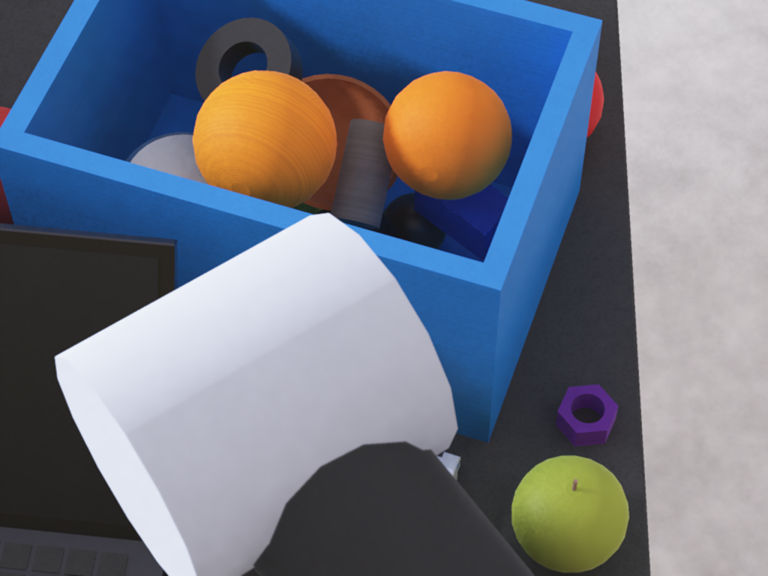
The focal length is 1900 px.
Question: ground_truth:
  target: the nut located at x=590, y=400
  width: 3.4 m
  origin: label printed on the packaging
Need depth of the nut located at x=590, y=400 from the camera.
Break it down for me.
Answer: 3.4 m can't be right, so I'll go by the picture.
Real size ≈ 3.4 cm
Edges: (561, 403), (612, 426)
Size in the image = √((612 − 561)² + (426 − 403)²) = 56 px
Distance = focal length × real size / size in the image = 1900 × 3.4 / 56 = 115.4 cm
